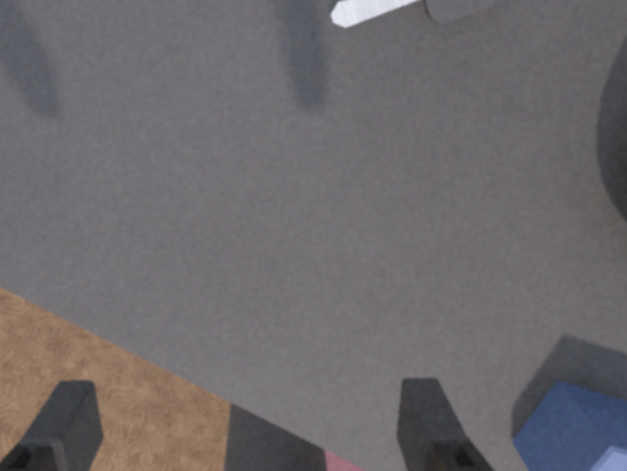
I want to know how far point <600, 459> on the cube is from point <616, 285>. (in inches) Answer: 2.4 inches
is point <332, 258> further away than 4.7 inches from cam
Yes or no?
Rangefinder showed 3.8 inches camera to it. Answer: No
